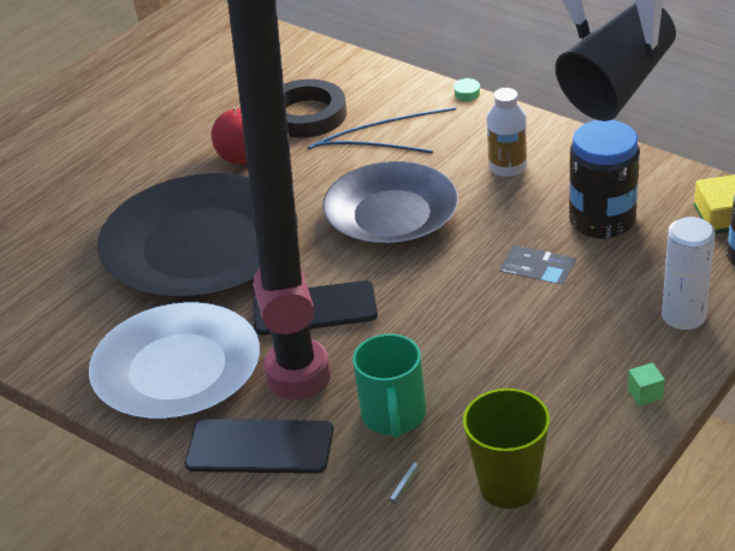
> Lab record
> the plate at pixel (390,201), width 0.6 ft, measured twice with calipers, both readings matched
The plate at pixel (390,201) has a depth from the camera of 6 ft.
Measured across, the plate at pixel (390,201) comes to 0.6 ft.
